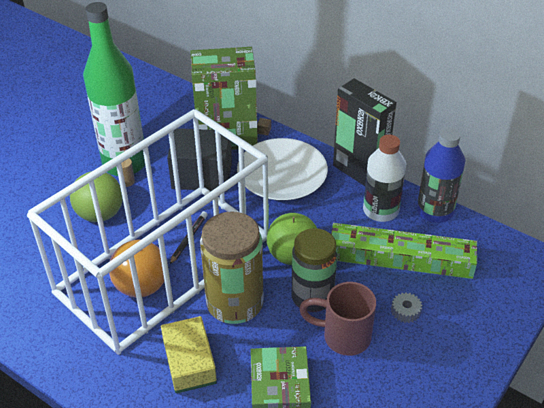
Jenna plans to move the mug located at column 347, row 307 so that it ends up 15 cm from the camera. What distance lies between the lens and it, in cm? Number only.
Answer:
114
